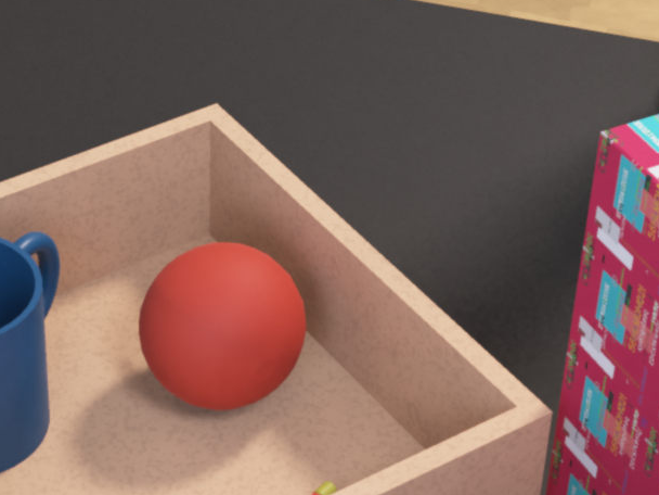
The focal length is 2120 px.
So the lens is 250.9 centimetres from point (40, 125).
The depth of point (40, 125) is 250.9 centimetres.
